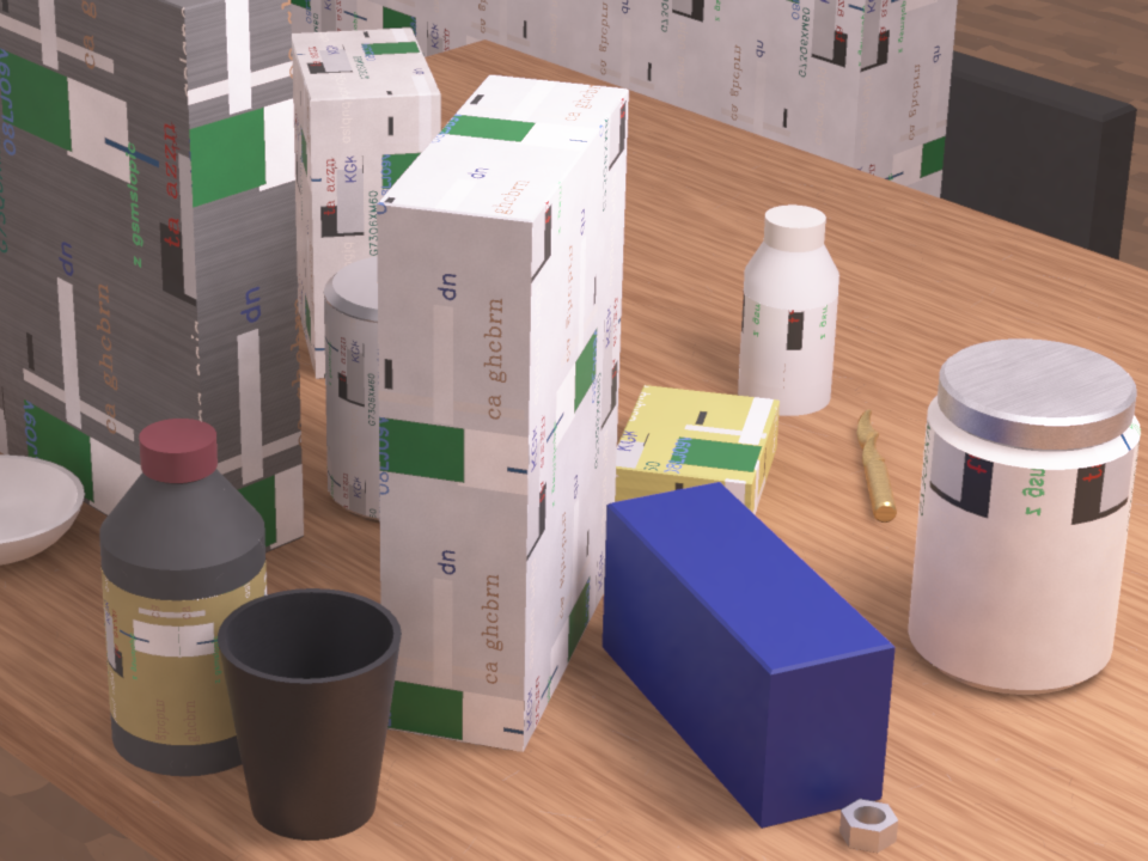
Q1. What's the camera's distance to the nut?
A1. ~41.6 inches

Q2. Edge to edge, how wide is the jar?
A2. ~3.3 inches

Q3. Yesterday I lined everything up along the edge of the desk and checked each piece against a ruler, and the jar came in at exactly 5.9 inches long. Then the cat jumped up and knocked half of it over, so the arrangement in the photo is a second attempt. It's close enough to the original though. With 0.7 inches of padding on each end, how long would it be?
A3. 7.3 inches

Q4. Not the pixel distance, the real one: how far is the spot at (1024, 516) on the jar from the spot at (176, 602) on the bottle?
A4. ~13.6 inches

